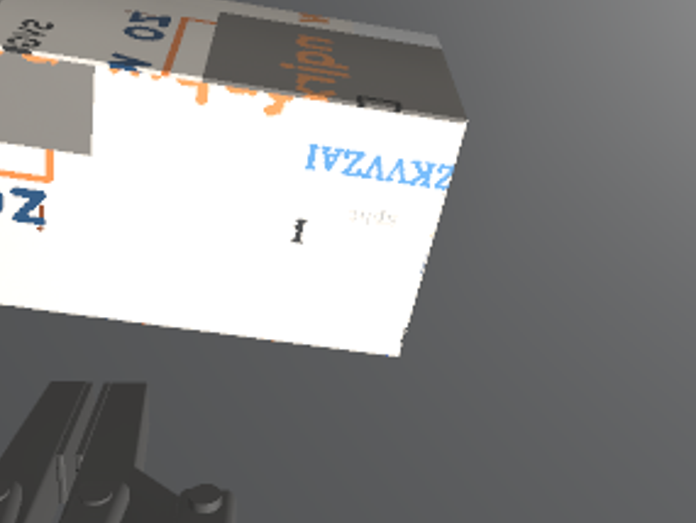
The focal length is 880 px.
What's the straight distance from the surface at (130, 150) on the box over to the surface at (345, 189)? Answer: 5.2cm
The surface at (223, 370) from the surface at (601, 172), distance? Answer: 14.7cm
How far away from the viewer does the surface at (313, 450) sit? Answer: 34.4cm
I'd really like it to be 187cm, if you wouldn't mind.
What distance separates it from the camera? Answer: 34.4cm
